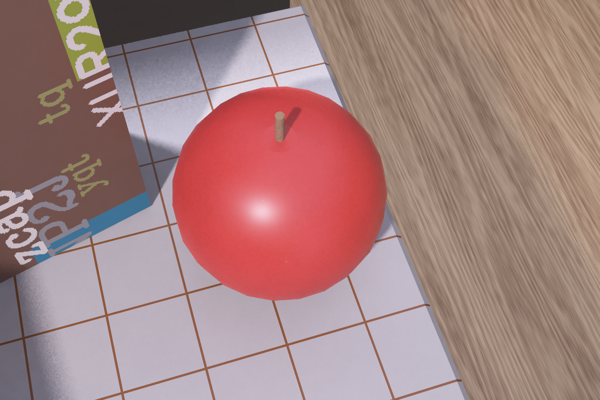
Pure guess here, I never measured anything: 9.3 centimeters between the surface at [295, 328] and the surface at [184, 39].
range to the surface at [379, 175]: 21.8 centimeters
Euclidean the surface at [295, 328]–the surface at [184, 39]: 12.3 centimeters
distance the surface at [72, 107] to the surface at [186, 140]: 3.5 centimeters
